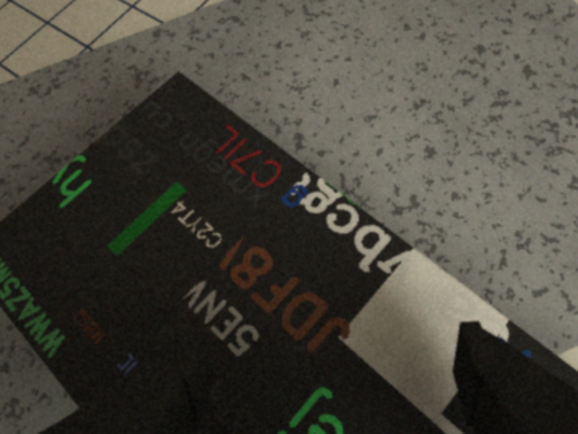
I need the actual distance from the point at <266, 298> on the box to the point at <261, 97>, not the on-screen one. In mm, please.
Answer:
approximately 121 millimeters
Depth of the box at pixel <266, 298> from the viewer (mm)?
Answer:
approximately 164 millimeters
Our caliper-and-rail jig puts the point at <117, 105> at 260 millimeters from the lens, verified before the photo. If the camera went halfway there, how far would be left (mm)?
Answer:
130 millimeters
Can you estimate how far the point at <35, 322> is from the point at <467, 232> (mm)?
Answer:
approximately 165 millimeters
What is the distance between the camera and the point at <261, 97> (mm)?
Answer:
approximately 248 millimeters
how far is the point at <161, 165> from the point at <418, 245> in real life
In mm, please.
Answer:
approximately 109 millimeters
